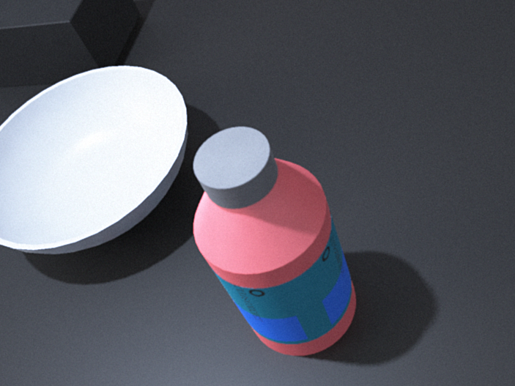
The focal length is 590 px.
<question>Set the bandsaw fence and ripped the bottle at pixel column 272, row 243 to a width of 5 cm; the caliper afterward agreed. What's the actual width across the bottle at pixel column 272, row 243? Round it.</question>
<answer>5 cm</answer>
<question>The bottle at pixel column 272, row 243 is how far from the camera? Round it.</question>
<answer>around 21 cm</answer>
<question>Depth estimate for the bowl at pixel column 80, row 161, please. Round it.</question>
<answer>around 39 cm</answer>
